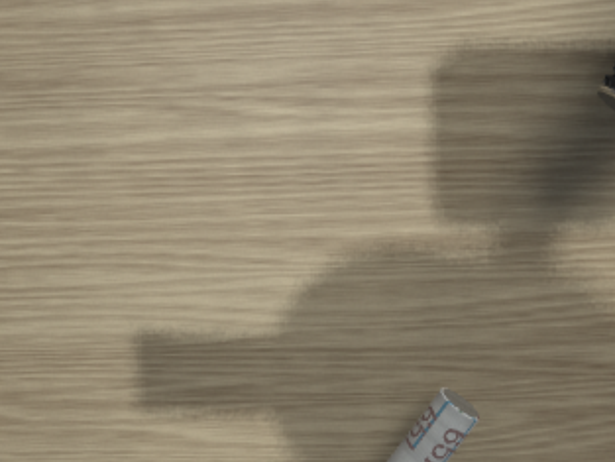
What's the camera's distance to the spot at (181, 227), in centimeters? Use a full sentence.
The depth of the spot at (181, 227) is 23.8 centimetres.

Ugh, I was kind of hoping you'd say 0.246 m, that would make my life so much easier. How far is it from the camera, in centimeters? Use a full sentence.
Seen from the camera, the spot at (181, 227) lies at a depth of 23.8 centimetres.

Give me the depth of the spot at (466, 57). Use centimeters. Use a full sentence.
The depth of the spot at (466, 57) is 22.1 centimetres.

